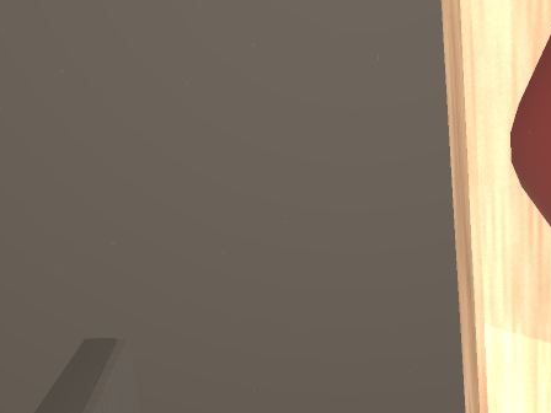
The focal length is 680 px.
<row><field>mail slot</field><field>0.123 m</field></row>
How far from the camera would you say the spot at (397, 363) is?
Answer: ~1.222 m
